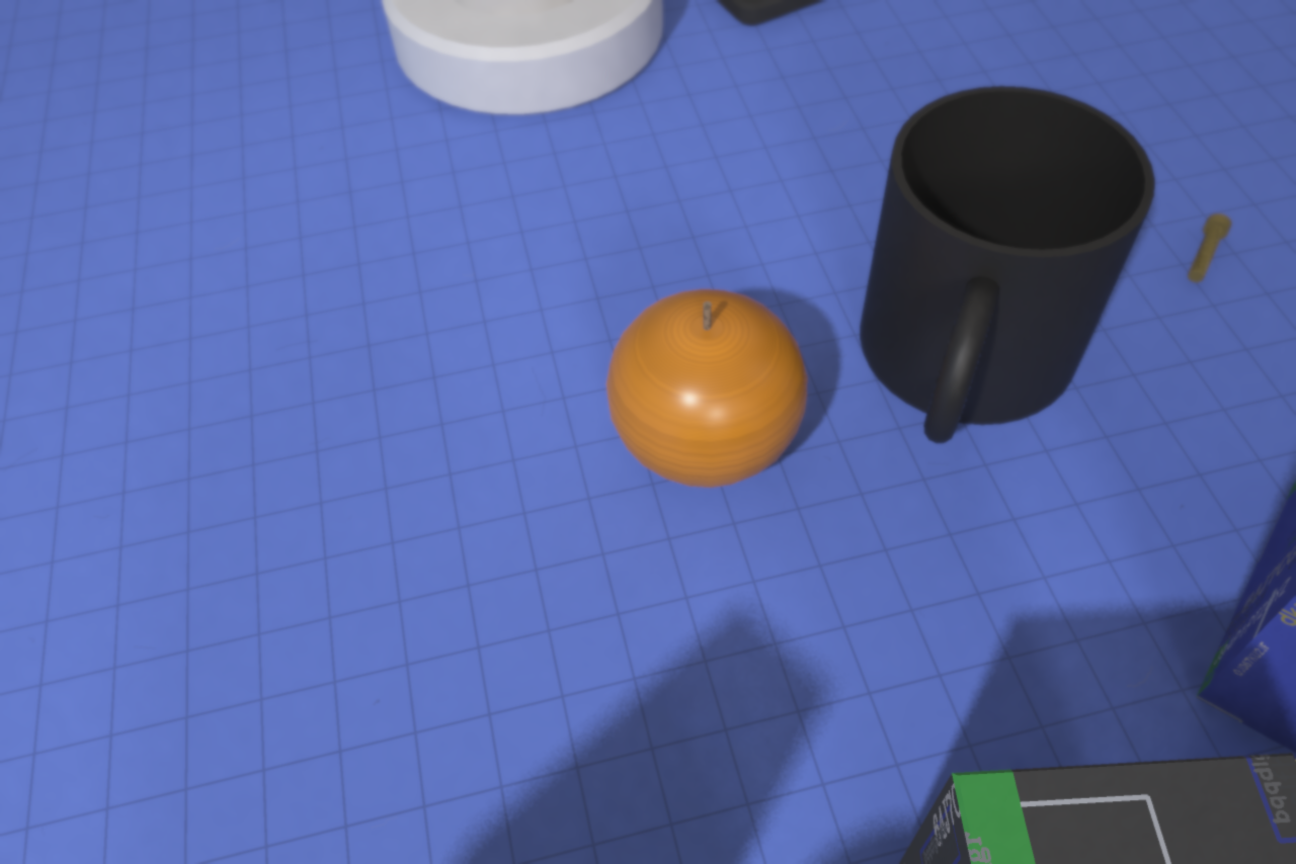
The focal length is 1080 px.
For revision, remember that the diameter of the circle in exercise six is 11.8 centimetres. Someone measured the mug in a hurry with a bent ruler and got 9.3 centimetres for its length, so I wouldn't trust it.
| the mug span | 11.3 centimetres |
